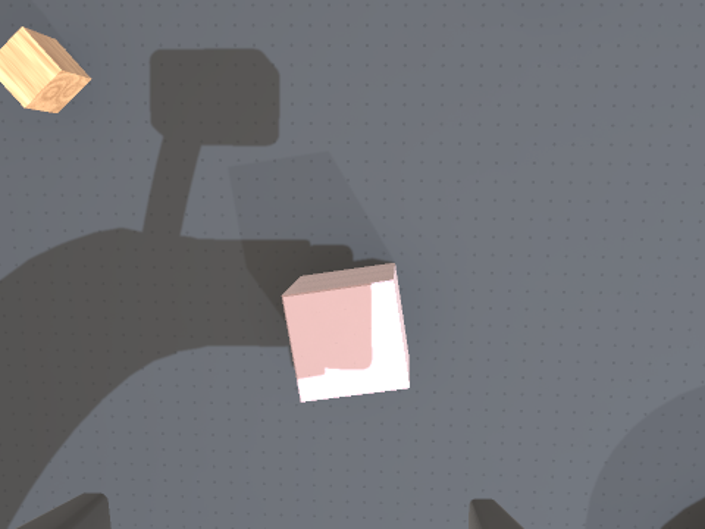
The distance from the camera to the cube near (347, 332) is 10.1 inches.
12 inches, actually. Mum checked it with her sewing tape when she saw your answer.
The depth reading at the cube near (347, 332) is 12 inches.
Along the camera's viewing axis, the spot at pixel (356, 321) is 11.9 inches out.
